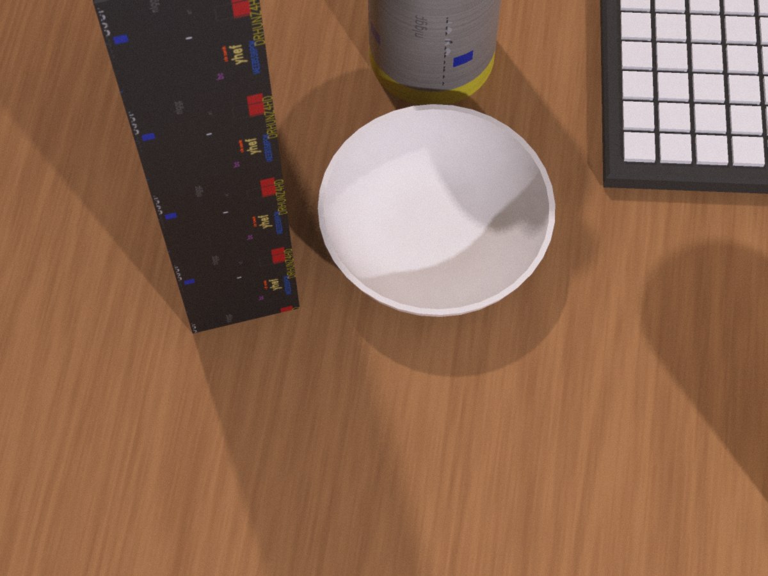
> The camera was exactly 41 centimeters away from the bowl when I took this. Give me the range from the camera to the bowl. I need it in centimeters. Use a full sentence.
Measured from the camera, the bowl is 41 centimeters away.
